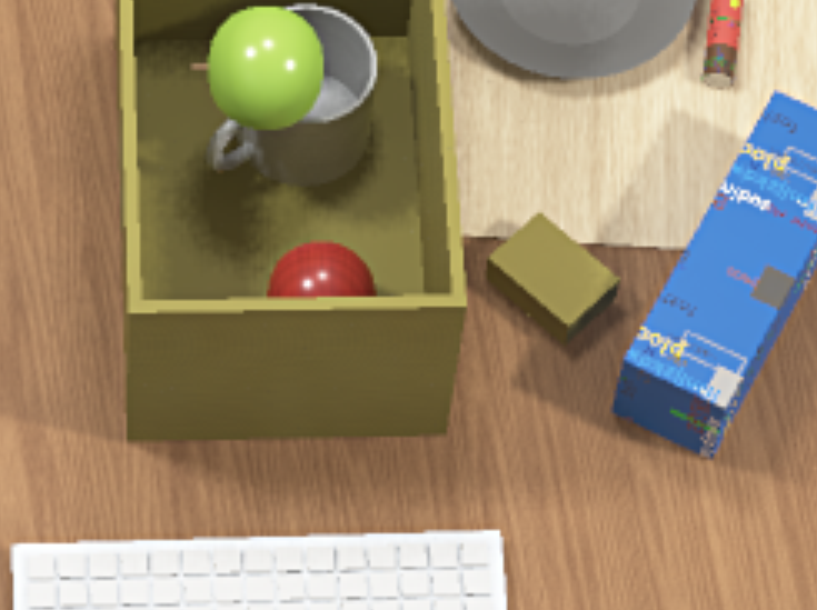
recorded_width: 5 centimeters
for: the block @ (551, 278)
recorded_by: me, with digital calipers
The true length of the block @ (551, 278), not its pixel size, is 7 centimeters.
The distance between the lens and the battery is 260 centimeters.
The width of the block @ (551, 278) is 5 centimeters.
